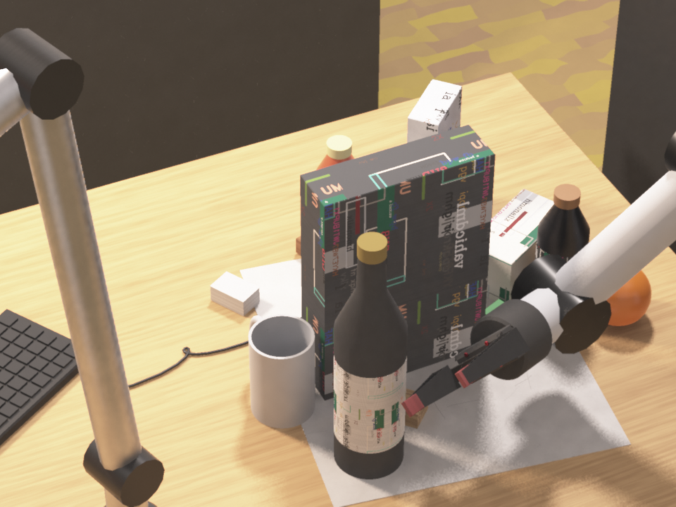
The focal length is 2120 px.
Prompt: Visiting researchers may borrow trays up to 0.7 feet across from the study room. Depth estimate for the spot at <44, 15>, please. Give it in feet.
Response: 11.8 feet

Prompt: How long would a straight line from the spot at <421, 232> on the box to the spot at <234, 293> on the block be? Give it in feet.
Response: 1 foot

